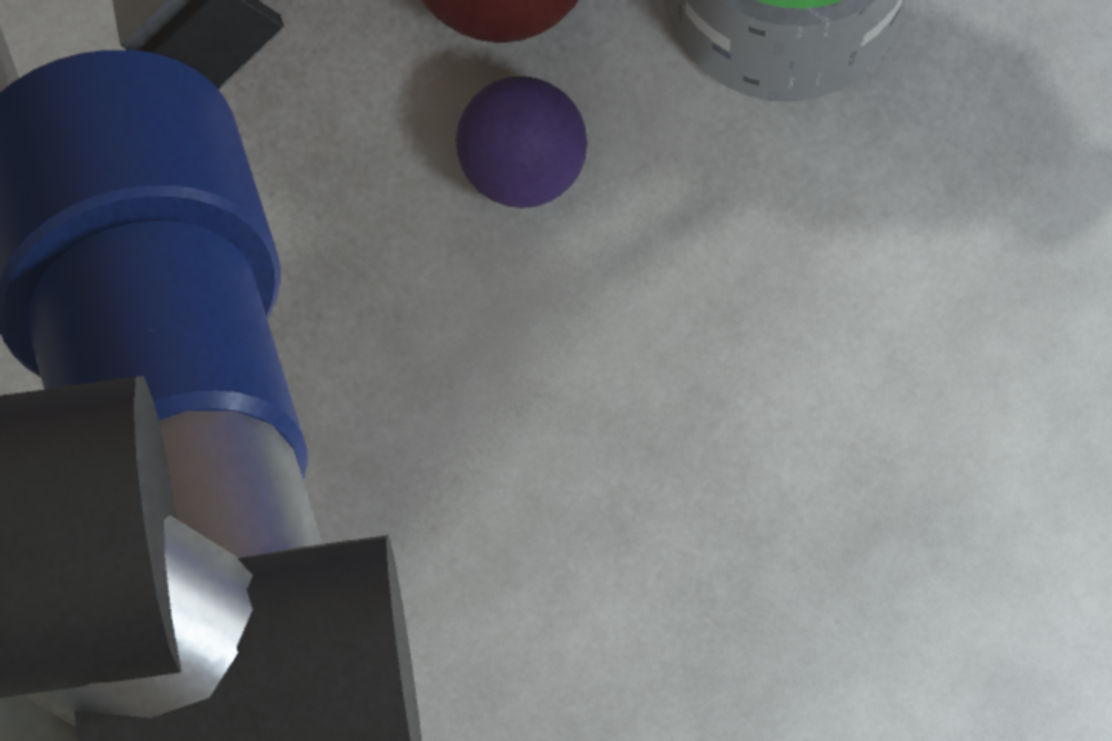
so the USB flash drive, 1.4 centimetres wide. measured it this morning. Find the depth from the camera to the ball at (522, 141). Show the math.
Physical size ≈ 4.2 cm
Opposite edges: (474, 95), (566, 188)
Size in the image = √((566 − 474)² + (188 − 95)²) = 131 px
Focal length ≈ 3420 px
Depth = focal length × physical size ÷ size in the image = 3420 × 4.2 ÷ 131 = 109.6 cm
